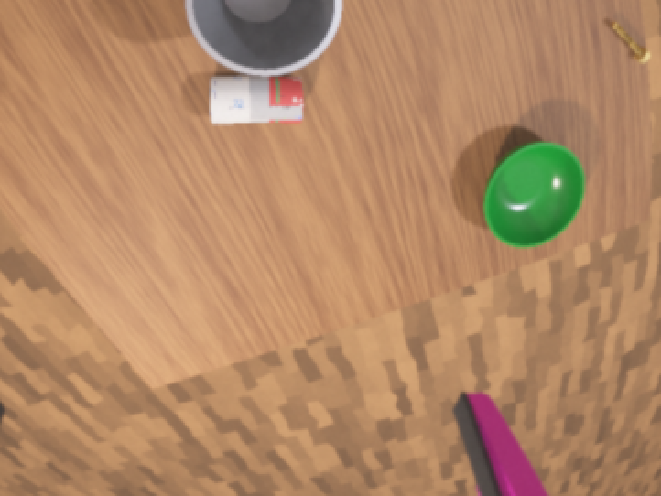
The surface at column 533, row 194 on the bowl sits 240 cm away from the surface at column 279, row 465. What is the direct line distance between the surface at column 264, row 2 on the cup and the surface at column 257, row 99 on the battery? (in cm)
roughly 9.2 cm

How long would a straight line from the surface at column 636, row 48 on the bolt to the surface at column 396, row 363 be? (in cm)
roughly 186.3 cm

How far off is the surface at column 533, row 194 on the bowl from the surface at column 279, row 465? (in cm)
240 cm

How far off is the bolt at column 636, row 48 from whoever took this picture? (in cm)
roughly 46.5 cm

